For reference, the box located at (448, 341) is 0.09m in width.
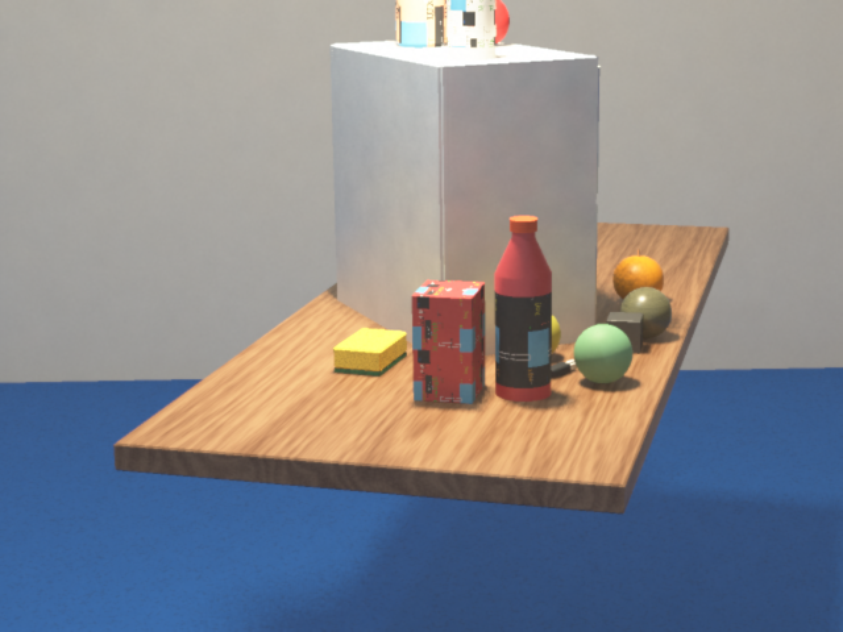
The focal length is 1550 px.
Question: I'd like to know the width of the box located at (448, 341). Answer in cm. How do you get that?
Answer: Physical size = 9.0 cm (as stated)
So the width is 9.0 cm.
